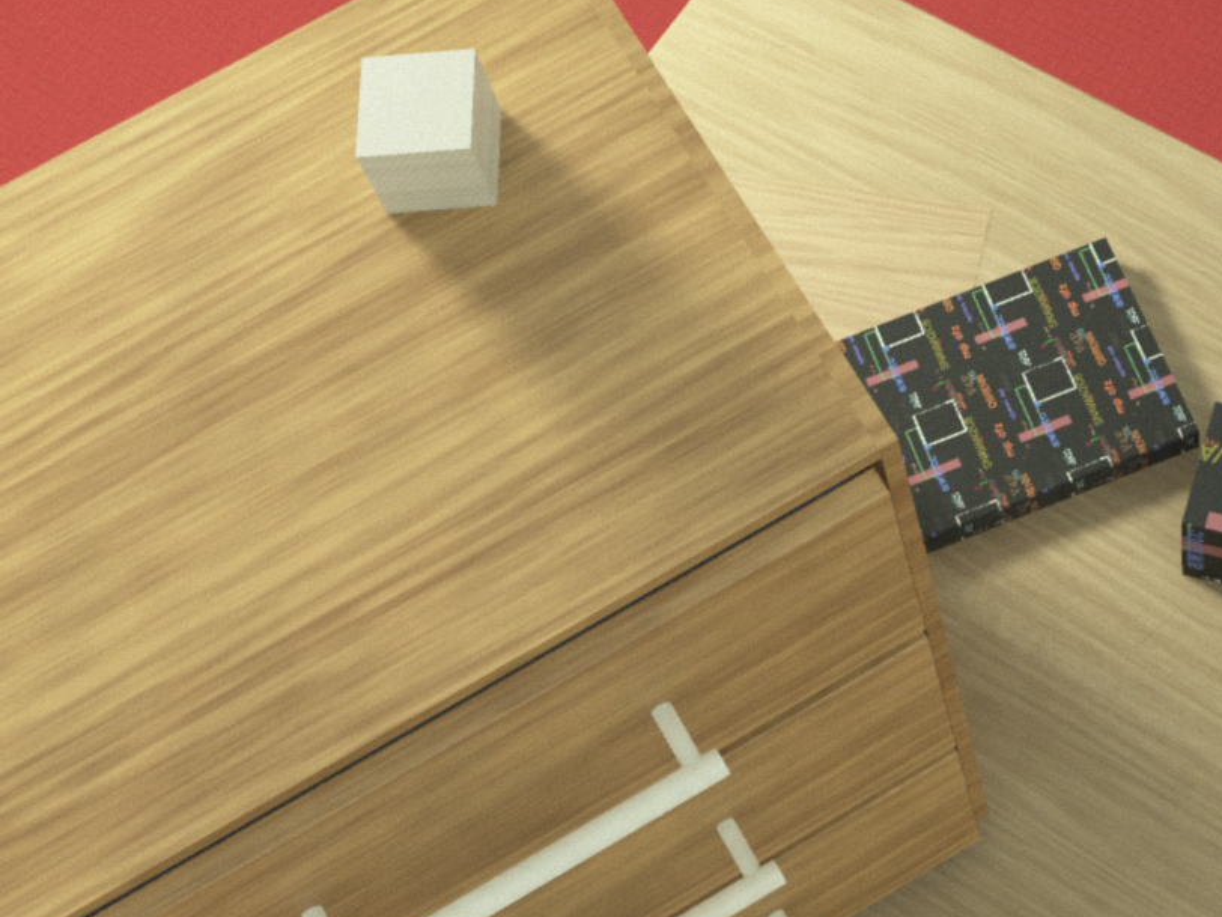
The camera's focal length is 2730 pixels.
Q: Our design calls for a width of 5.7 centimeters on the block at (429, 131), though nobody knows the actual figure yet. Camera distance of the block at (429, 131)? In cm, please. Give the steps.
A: Actual size ≈ 5.4 cm
Edges: (357, 136), (499, 125)
Size in pixels = sqrt((499 - 357)^2 + (136 - 125)^2) = 142 px
Depth = focal length * actual size / size in pixels = 2730 * 5.4 / 142 = 103.8 cm
